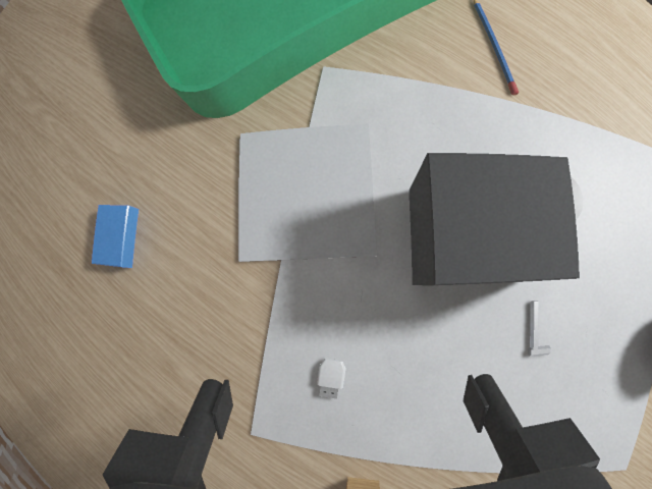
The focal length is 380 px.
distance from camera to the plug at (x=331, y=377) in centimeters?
Roughly 28.3 cm from the viewpoint.
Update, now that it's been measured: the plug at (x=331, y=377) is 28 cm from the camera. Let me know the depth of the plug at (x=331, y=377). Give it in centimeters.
The depth is 28 cm.
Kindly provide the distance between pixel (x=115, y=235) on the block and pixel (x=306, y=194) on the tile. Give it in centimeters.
I get 17 cm.
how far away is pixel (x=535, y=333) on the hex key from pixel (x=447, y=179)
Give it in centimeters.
I get 15.9 cm.
